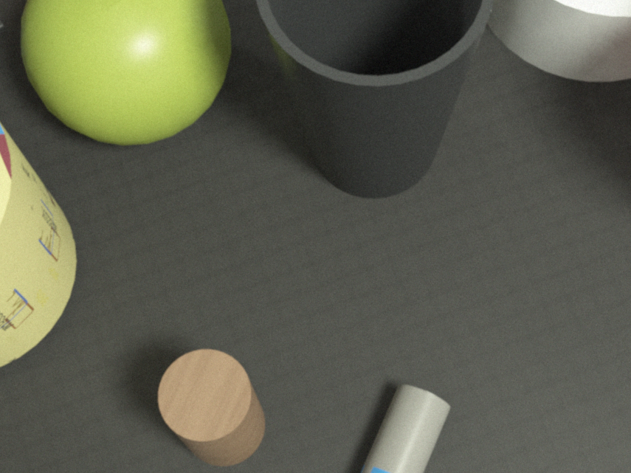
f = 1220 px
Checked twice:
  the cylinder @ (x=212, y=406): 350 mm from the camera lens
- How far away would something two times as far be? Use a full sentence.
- That comes to 700 mm.
